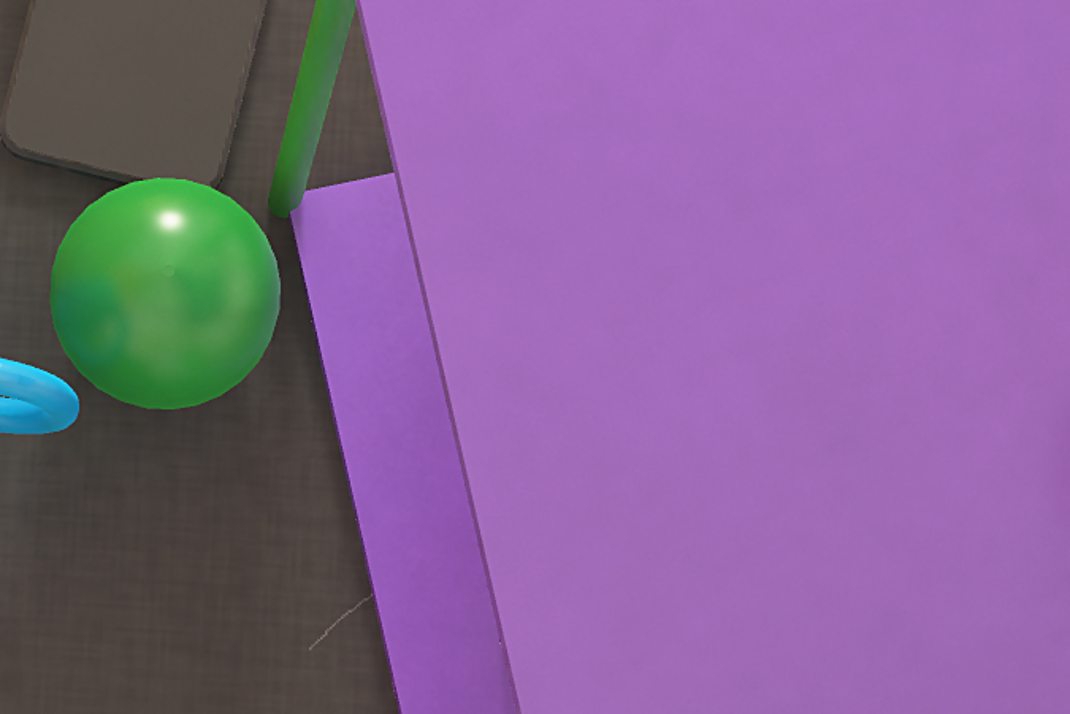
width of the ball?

Around 0.2 feet

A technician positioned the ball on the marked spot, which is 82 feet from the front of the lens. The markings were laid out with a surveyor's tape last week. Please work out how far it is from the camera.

It looks closer to 4.4 feet, so I'd double-check that 82 feet.

